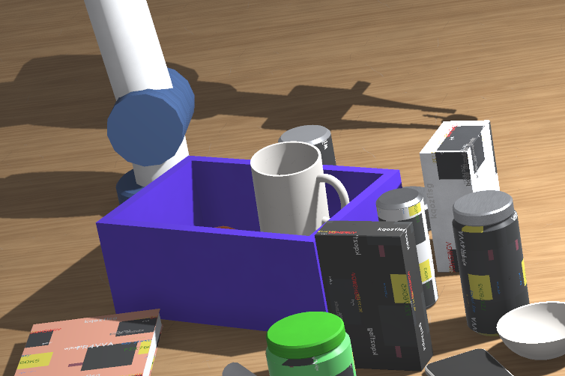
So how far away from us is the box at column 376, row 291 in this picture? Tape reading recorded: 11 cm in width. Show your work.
Real span ≈ 11.0 cm (your figure)
Edge pixels: (326, 303), (422, 288)
Span in the image = sqrt((422 - 326)^2 + (303 - 288)^2) = 97 px
Focal length ≈ 2250 px
Distance from the camera = focal length * real span / span in the image = 2250 * 11.0 / 97 = 255.2 cm
